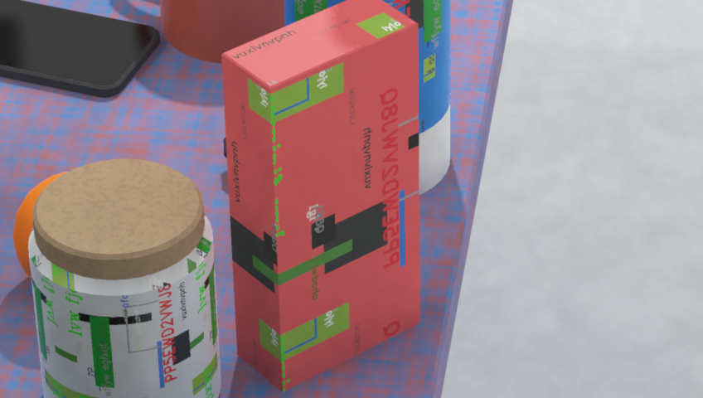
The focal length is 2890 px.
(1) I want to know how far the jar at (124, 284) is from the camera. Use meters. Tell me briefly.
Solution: Estimated at 1.34 m.
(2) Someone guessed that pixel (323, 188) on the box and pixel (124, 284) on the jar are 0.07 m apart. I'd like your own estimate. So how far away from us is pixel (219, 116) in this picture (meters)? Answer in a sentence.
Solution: I'd estimate 1.63 m.
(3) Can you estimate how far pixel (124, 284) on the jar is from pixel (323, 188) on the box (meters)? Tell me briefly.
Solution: Estimated: 0.11 m.
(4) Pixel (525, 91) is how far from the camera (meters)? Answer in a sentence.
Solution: The camera is 3.16 m from pixel (525, 91).
